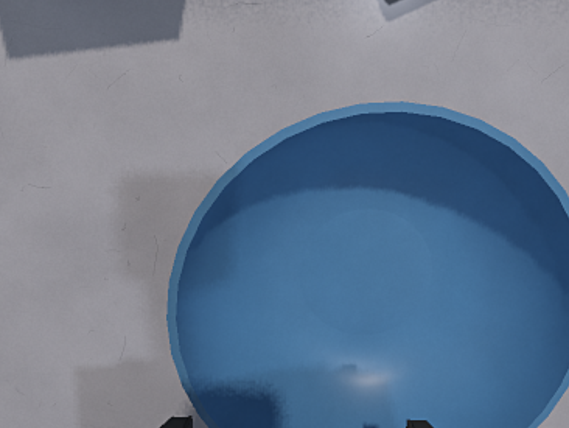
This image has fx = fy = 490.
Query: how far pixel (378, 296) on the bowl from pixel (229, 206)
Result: About 7.9 cm.
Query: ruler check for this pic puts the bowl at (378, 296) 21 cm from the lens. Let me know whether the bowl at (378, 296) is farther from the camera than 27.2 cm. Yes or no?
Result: No.
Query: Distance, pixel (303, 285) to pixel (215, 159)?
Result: About 6.4 cm.
